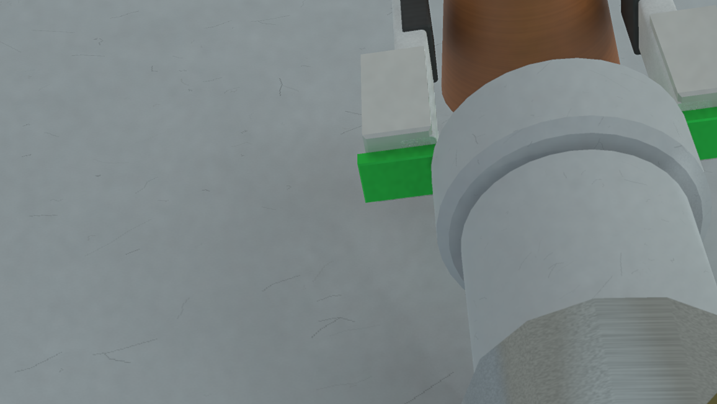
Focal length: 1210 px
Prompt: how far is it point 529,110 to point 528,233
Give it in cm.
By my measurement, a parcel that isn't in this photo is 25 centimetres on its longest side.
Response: 4

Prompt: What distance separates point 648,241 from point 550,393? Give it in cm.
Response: 5.5

